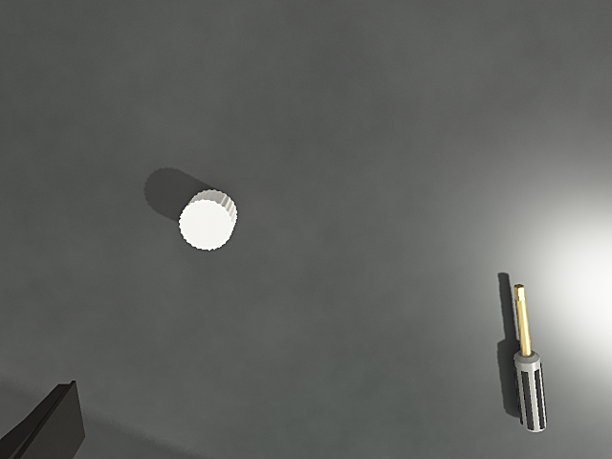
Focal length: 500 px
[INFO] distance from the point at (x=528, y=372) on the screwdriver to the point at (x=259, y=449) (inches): 8.4
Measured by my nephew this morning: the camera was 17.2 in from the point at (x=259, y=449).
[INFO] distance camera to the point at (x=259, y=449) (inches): 17.2
